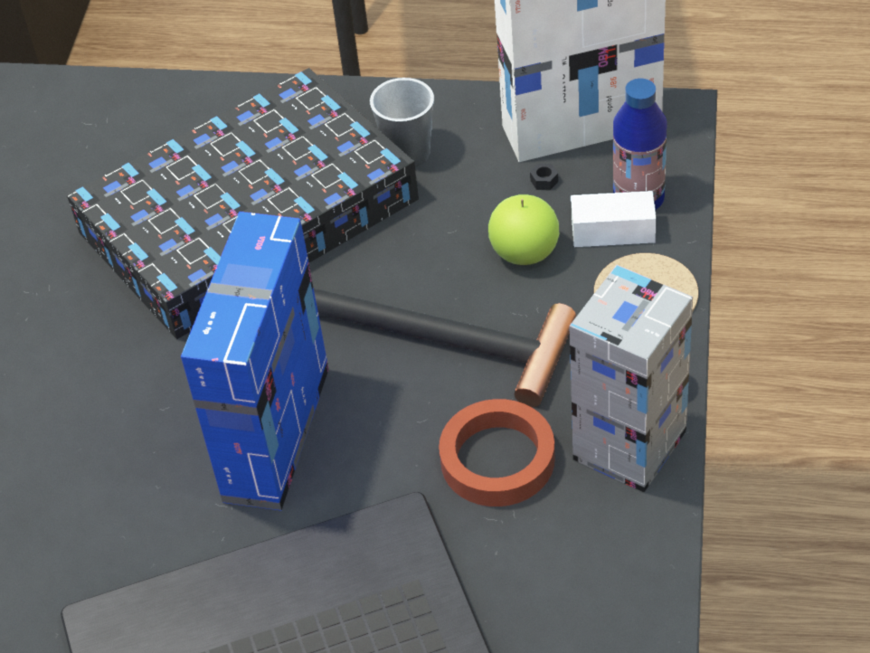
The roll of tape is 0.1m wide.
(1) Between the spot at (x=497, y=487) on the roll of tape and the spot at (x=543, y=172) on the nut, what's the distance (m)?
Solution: 0.41m.
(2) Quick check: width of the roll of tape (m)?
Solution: 0.1m.
